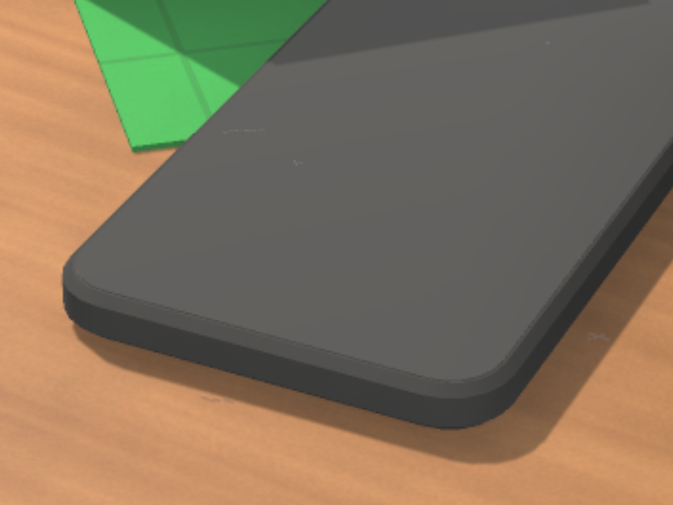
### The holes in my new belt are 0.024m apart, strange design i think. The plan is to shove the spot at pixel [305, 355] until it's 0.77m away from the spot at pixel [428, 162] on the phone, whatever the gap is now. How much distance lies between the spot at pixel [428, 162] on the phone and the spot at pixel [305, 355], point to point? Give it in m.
My estimate is 0.05m.

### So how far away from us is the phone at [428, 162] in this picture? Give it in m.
Around 0.5m.

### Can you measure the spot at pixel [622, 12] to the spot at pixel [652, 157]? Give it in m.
0.05m

